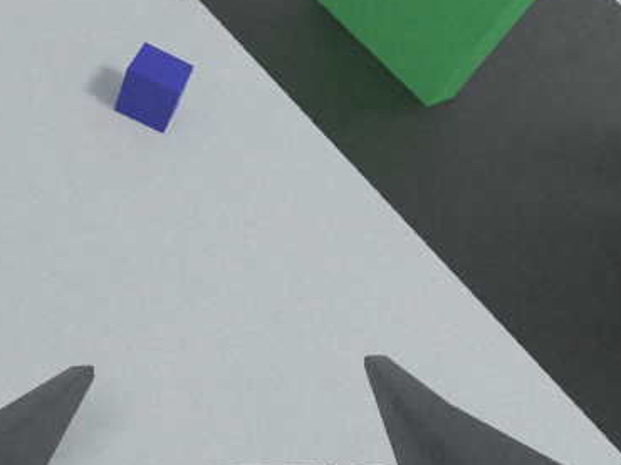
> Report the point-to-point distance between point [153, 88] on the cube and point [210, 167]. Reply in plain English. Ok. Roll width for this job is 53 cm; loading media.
The segment joining point [153, 88] on the cube and point [210, 167] has a length of 4.6 cm.
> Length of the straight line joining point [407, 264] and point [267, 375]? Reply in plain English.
The 3D distance between point [407, 264] and point [267, 375] comes to 11.4 cm.
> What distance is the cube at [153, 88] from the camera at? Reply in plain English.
The distance between the lens and the cube at [153, 88] is 26.8 cm.
